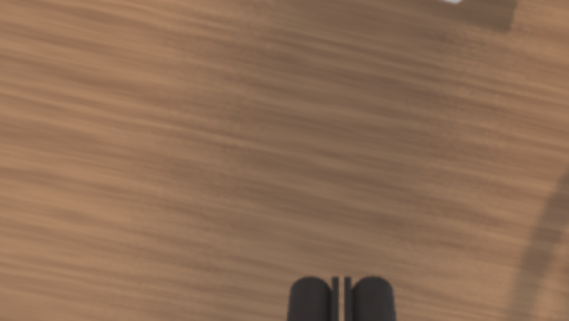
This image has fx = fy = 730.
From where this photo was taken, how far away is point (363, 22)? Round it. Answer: 23 cm.
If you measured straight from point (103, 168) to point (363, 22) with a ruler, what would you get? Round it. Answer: 10 cm.
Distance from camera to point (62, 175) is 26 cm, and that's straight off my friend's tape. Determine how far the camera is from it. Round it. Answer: 26 cm.
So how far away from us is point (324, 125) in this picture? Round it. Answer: 25 cm.
